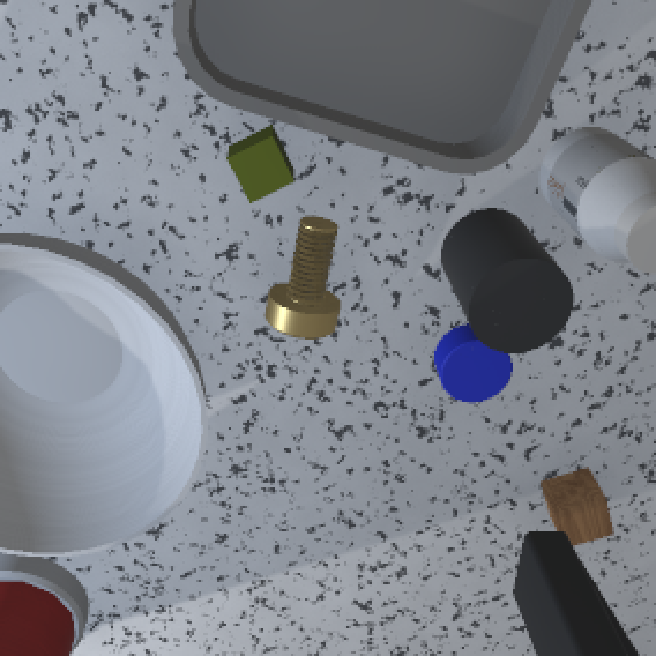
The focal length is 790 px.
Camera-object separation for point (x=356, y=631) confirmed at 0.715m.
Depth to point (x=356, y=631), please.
I'll go with the given 0.715m.
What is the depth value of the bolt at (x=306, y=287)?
Depth: 0.52m.
